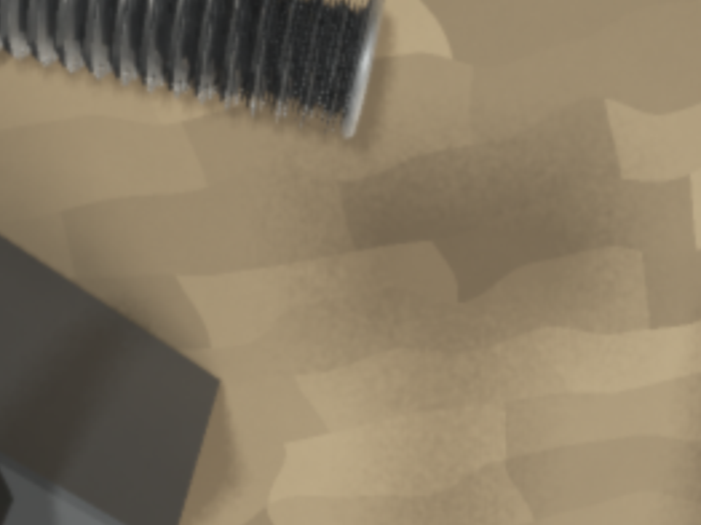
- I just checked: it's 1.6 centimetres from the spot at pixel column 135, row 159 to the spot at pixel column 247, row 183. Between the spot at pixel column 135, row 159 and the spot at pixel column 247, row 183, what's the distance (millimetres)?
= 16
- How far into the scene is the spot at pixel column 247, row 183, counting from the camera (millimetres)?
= 164
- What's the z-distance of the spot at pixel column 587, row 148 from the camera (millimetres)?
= 160
